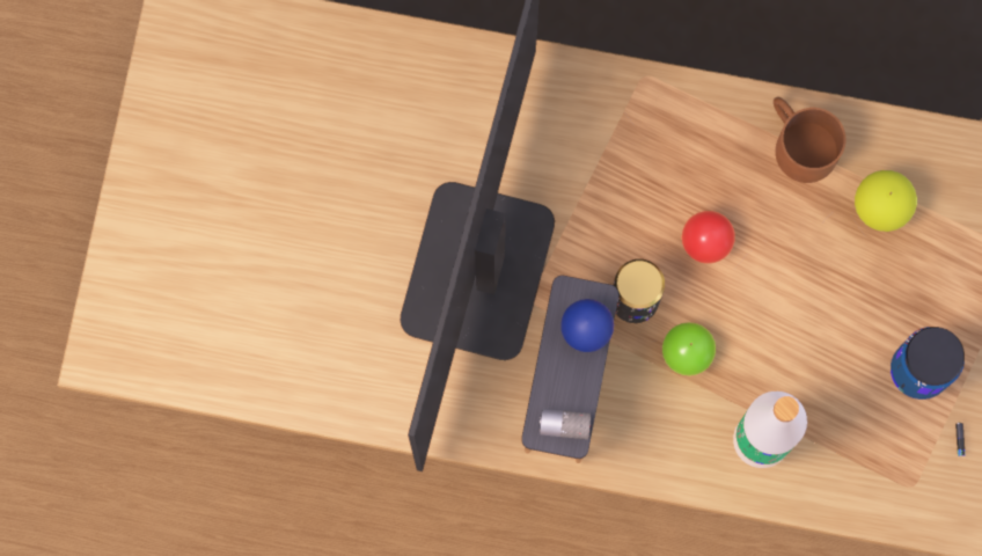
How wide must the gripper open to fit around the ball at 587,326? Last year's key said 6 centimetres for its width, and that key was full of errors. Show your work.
Depth ~ 322.2 cm
Endpoints: (561, 325), (613, 325)
Span in the image = 613 - 561 = 52 px
Focal length ~ 2590 px
Physical span = depth * span in the image / focal length = 322.2 * 52 / 2590 = 6.5 cm
